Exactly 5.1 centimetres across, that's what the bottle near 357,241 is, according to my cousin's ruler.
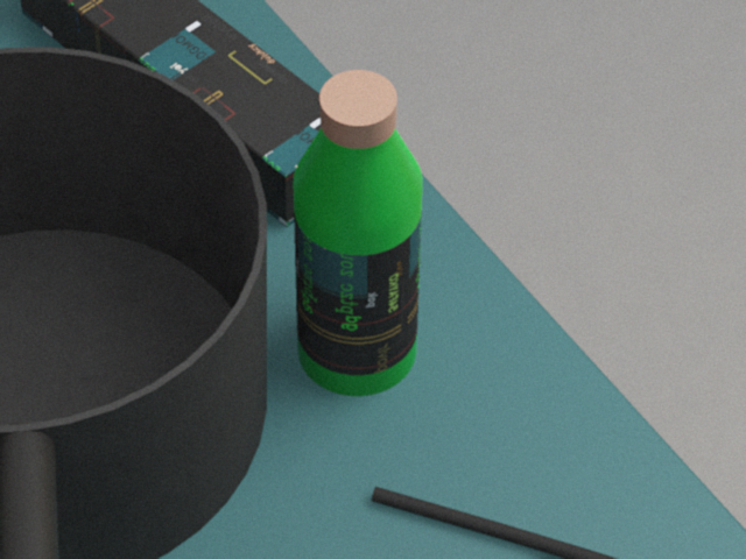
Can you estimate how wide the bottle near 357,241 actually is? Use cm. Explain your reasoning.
Physical span ≈ 5.1 cm, as given
There's nothing to calculate: the width is 5.1 cm.
